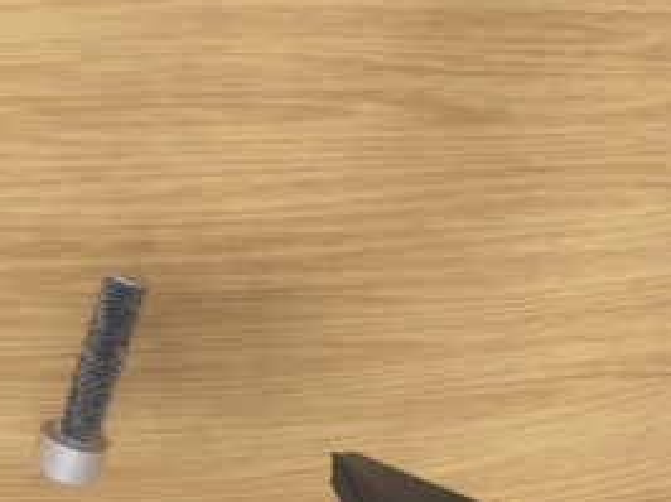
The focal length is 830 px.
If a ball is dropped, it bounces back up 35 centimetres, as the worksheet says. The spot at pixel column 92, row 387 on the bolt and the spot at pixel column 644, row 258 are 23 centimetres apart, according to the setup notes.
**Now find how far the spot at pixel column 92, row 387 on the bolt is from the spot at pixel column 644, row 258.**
Based on your figure, 23 centimetres.

